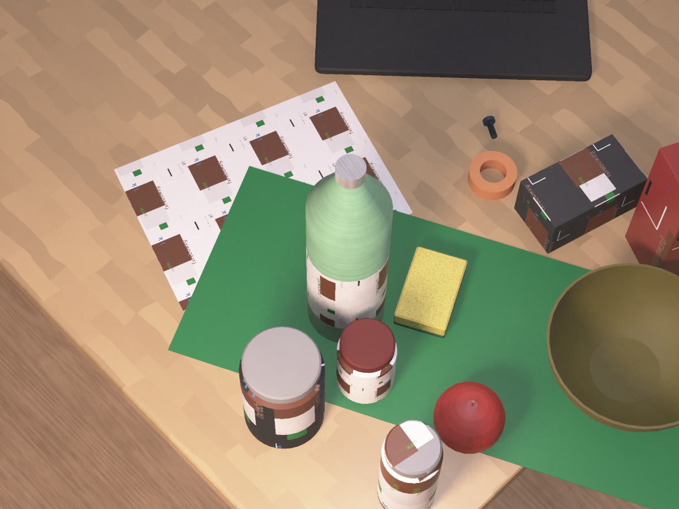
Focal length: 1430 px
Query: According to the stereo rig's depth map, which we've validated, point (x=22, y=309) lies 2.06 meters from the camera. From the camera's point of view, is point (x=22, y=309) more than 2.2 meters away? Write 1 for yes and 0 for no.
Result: 0
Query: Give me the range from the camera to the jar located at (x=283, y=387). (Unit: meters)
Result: 1.23 meters.
